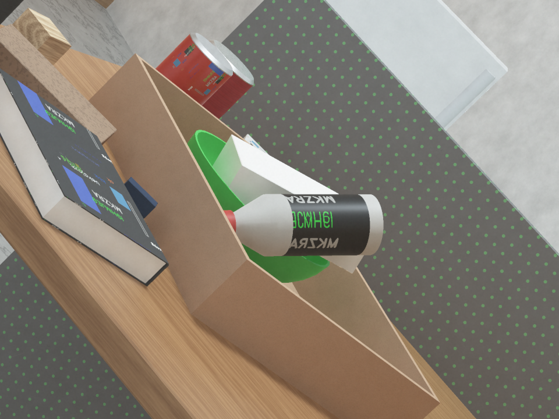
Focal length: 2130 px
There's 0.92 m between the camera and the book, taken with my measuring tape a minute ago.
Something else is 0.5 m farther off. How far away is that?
1.42 m

